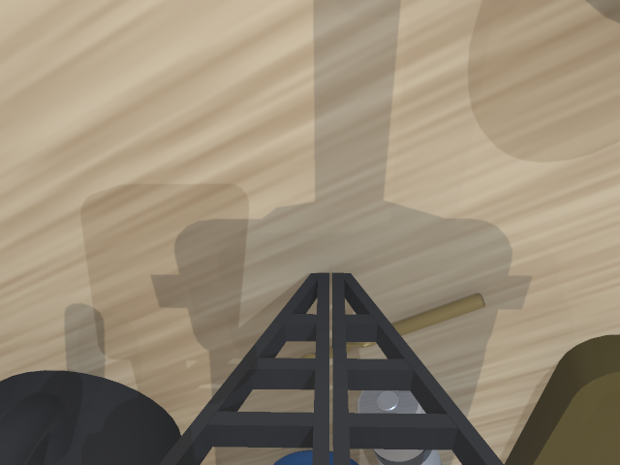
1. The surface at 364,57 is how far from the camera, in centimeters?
roughly 9.6 cm
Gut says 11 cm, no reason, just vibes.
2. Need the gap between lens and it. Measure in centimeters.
roughly 9.6 cm
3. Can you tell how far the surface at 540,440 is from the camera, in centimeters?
roughly 15.6 cm
